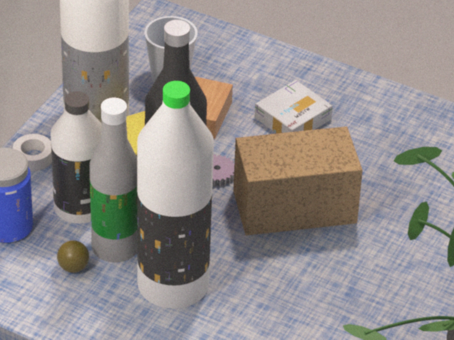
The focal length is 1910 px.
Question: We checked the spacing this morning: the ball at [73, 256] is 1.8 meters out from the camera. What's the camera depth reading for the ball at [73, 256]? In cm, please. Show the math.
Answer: Distance ≈ 180.0 cm, as given
No estimate is needed, so the answer is 180.0 cm.
